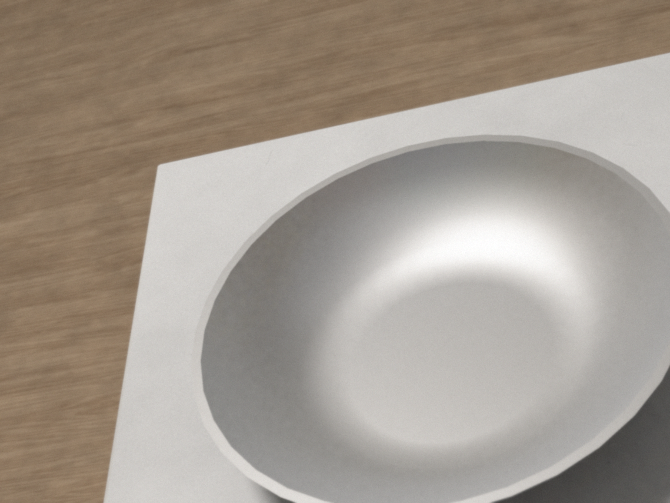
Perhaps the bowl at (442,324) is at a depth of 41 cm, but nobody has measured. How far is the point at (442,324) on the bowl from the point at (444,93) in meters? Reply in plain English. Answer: 1.611 m
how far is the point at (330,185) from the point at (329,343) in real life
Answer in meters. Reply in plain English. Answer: The distance is about 0.052 m.
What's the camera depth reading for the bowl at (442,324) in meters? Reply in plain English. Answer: The camera is 0.431 m from the bowl at (442,324).
